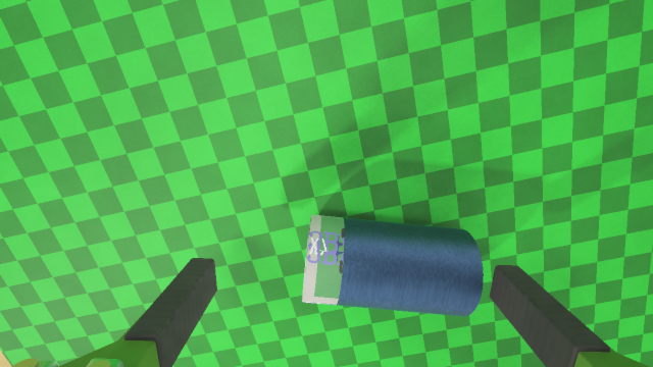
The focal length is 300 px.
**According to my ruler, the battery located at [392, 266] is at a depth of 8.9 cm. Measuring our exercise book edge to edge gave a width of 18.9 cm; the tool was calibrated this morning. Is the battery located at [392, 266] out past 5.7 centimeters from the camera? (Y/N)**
Y

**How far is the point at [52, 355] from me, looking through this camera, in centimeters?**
13.6 centimeters.

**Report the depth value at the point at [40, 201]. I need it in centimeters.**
11.3 centimeters.

